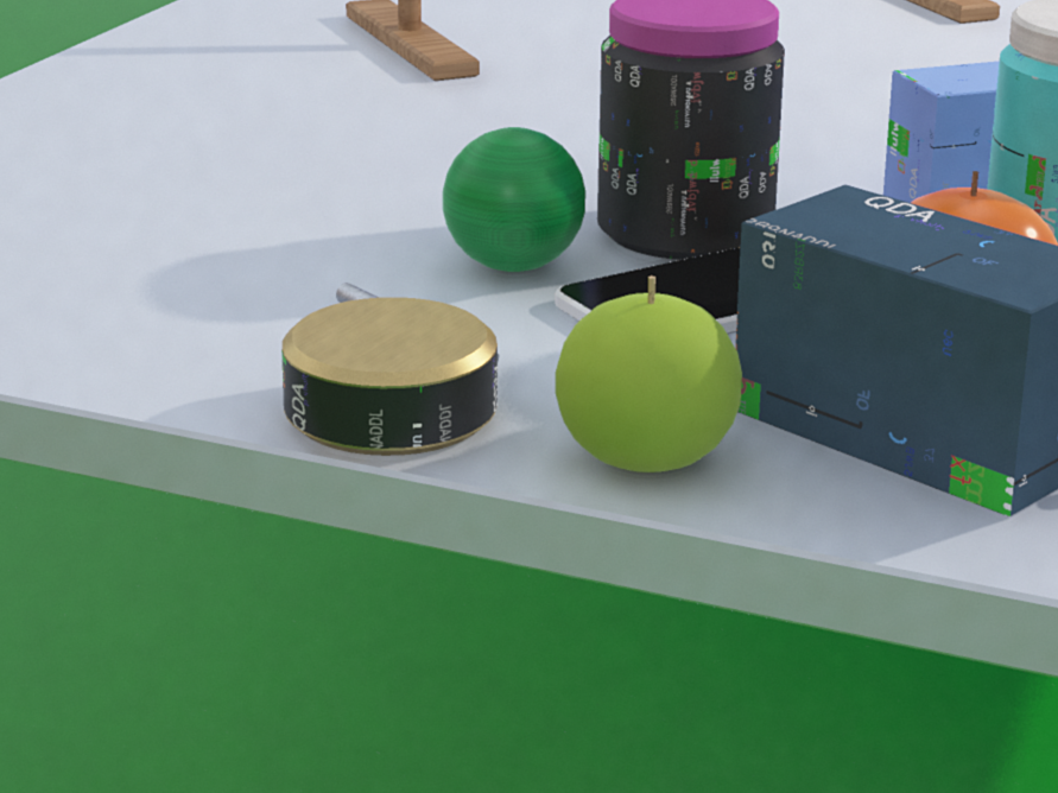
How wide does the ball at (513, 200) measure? 6 centimeters
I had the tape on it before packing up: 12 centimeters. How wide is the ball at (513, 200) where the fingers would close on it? 12 centimeters
